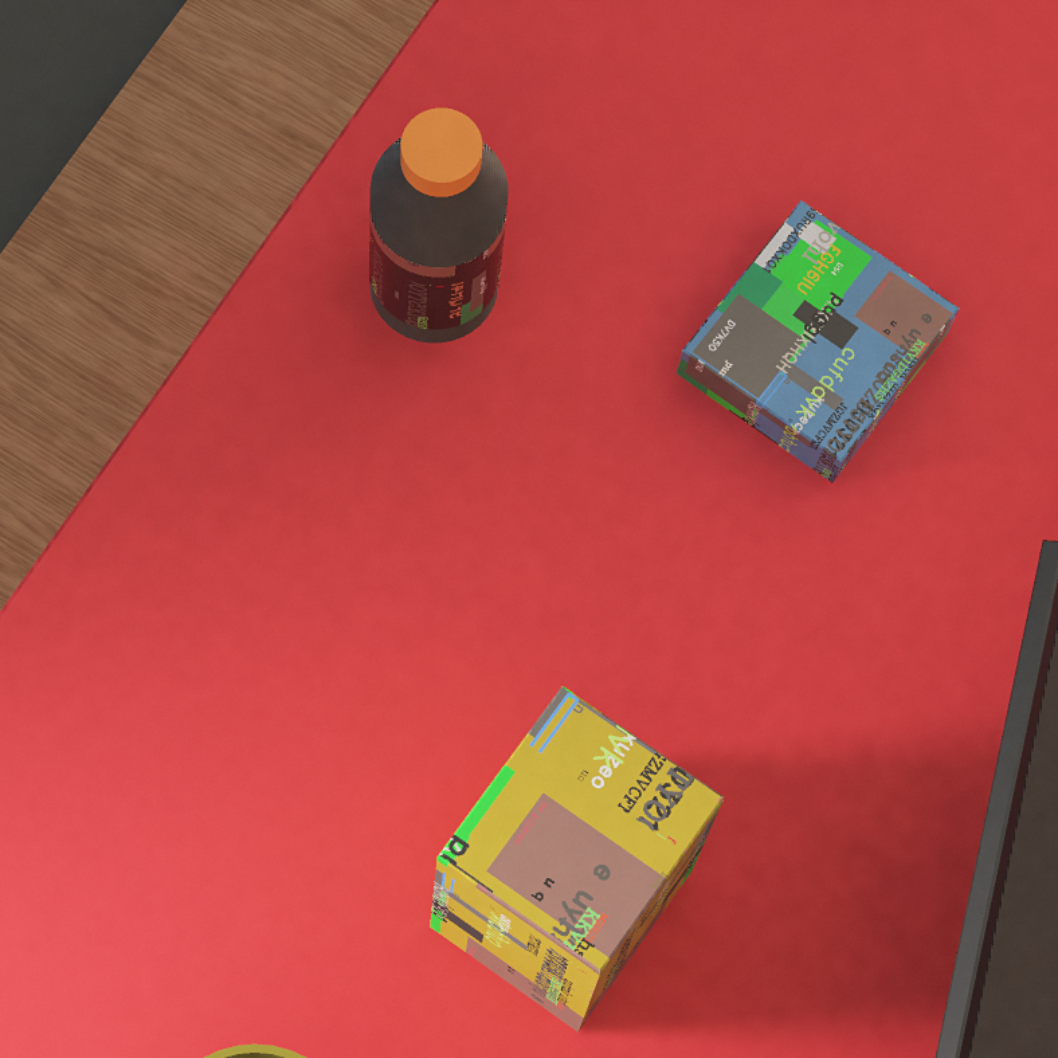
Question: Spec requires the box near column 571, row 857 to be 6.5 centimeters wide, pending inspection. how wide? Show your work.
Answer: Distance from the camera ≈ 115.8 cm
Opposite edges: (482, 795), (656, 918)
Apparent span = sqrt((656 - 482)^2 + (918 - 795)^2) = 213 px
Focal length ≈ 3320 px
Actual span = distance from the camera * apparent span / focal length = 115.8 * 213 / 3320 = 7.4 cm
